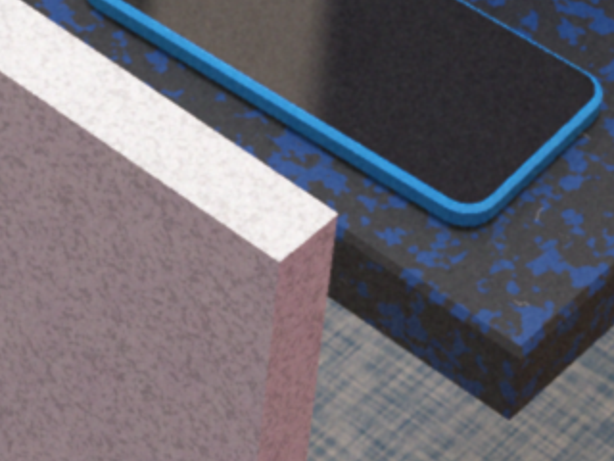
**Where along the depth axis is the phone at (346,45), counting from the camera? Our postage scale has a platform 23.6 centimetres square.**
approx. 108.1 centimetres

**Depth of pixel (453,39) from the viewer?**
approx. 108.6 centimetres

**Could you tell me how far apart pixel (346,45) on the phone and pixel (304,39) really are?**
approx. 1.2 centimetres

